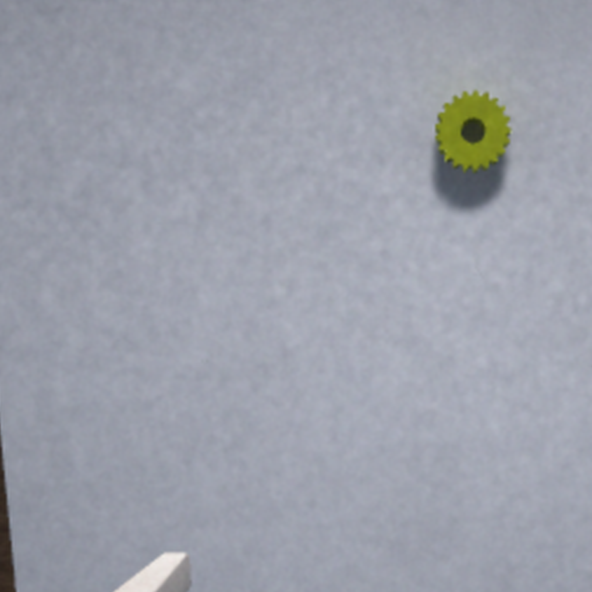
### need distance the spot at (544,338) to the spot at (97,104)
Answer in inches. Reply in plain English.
The vector from the spot at (544,338) to the spot at (97,104) has a length of 8 inches.

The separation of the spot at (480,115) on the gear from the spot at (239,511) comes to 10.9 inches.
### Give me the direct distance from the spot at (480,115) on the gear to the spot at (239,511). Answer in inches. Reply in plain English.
From the spot at (480,115) on the gear to the spot at (239,511) it is 10.9 inches.

